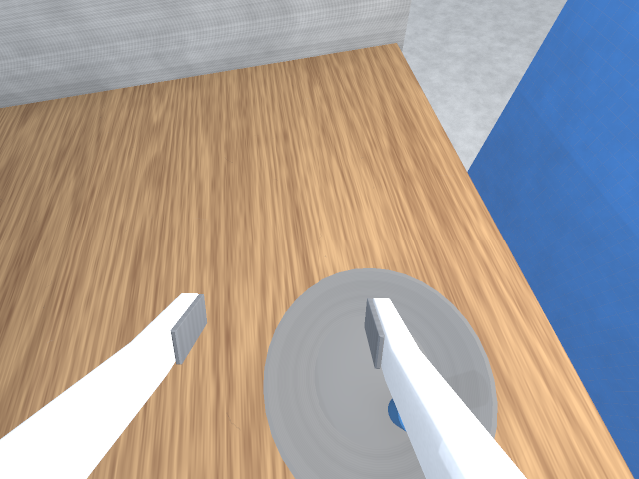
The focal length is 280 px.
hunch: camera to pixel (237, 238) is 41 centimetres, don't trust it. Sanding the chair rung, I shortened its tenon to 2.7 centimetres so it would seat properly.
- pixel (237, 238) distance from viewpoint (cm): 29.8
